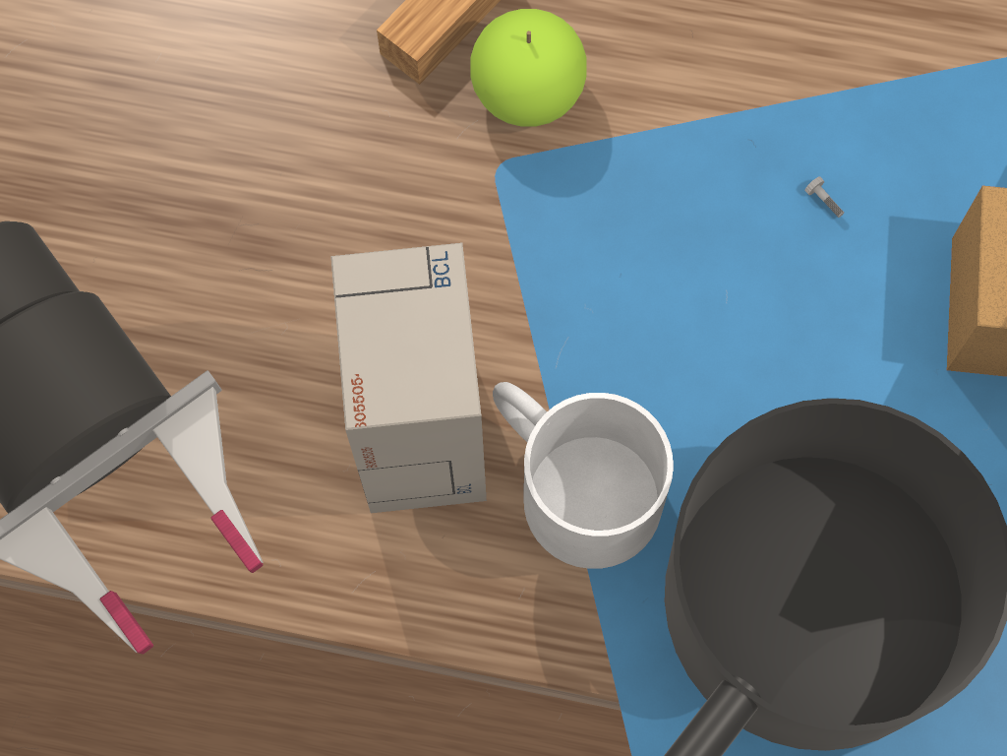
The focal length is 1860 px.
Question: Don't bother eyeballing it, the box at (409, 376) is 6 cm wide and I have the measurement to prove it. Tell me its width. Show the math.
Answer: Actual span ~ 6.0 cm (from the question)
There's nothing to calculate: the width is 6.0 cm.
